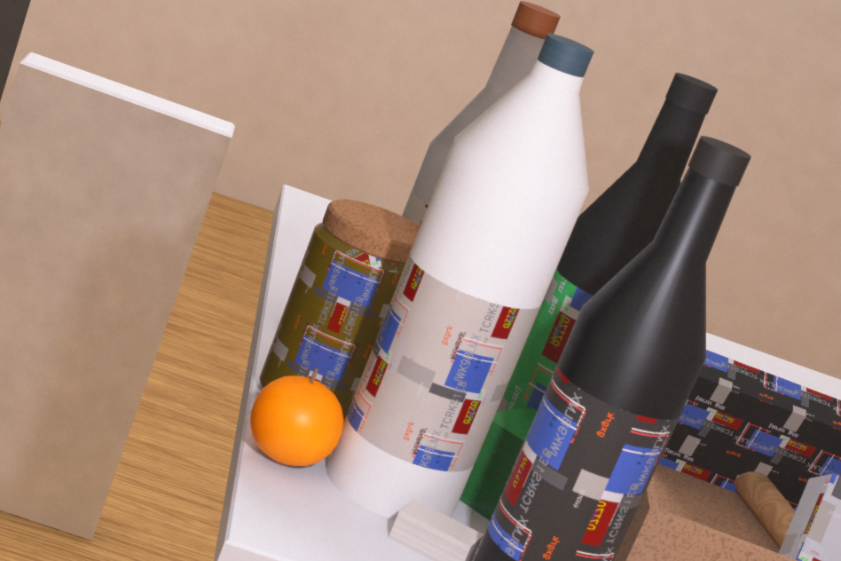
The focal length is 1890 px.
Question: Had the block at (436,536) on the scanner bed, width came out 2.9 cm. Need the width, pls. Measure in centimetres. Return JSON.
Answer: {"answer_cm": 2.9}

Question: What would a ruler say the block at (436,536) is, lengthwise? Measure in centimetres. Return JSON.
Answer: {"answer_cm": 5.2}

